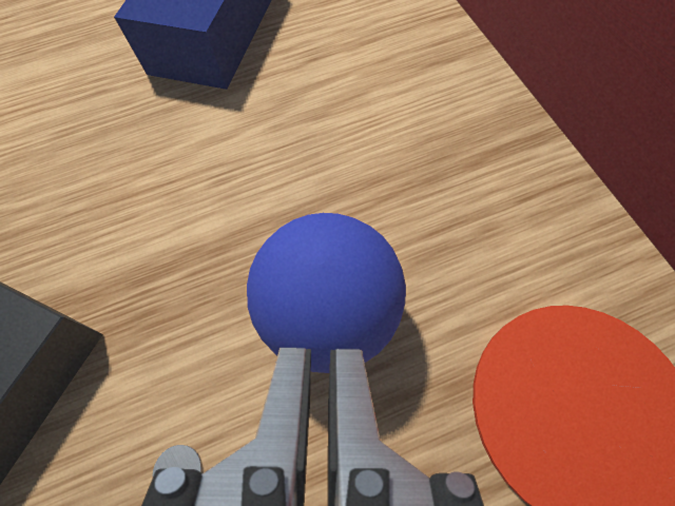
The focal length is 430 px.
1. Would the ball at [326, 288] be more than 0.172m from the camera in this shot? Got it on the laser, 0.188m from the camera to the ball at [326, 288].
yes
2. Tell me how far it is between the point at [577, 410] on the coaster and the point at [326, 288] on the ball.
0.161m
